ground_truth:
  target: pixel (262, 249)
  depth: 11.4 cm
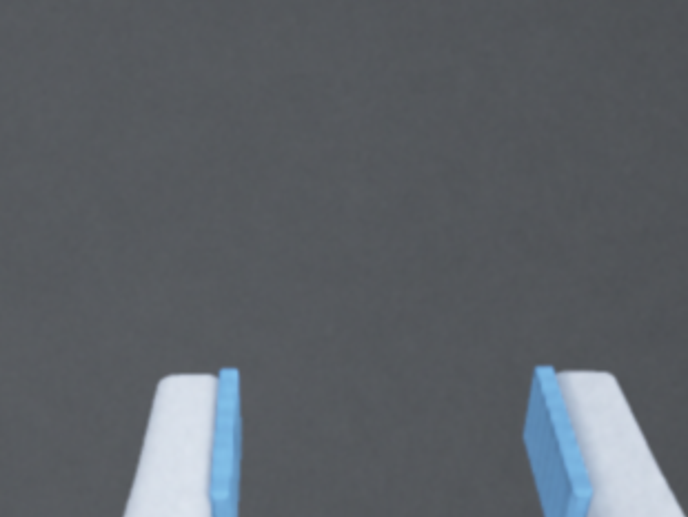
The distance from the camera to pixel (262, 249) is 11.4 cm.
